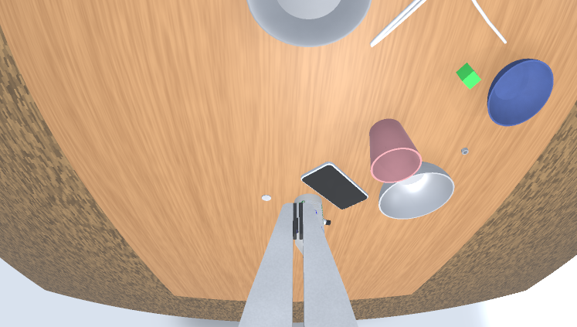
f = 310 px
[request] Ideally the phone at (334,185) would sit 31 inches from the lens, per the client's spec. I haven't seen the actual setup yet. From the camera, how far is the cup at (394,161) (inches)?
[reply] approximately 19.5 inches
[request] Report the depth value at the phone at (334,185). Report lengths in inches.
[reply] approximately 23.5 inches
